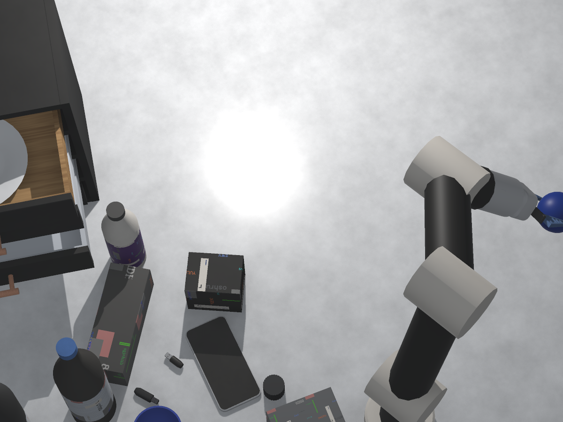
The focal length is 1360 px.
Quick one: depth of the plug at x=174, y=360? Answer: 2.31 meters.
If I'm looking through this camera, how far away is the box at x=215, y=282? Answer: 2.29 meters.
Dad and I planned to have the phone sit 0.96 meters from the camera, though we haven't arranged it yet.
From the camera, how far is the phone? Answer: 2.31 meters.
